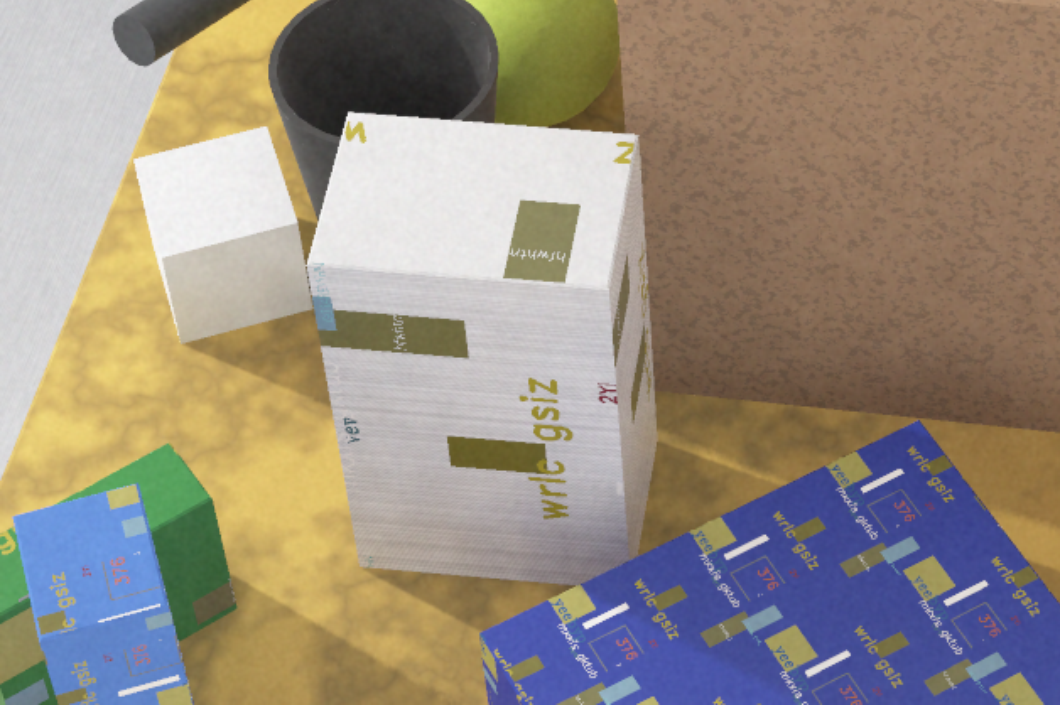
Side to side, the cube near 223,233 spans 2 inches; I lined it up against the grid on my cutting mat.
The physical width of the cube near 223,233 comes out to 2 inches.
